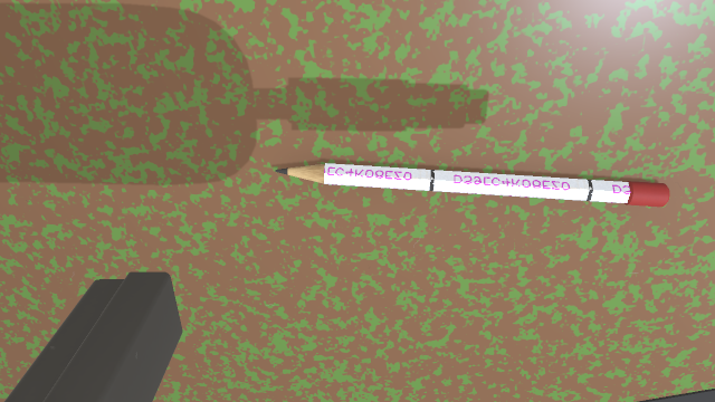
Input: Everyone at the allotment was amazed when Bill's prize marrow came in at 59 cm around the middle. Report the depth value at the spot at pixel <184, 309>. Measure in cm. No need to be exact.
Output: 25 cm
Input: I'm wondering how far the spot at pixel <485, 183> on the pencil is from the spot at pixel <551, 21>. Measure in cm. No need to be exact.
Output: 6 cm
